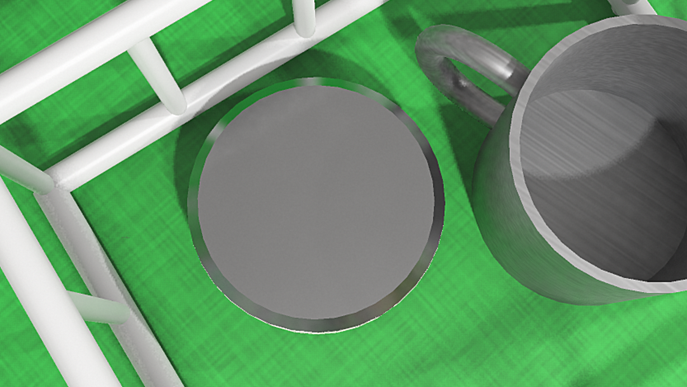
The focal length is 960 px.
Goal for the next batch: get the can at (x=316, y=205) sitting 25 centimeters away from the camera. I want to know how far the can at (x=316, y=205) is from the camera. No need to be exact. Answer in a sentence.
Seen from the camera, the can at (x=316, y=205) lies at a depth of 31 centimeters.
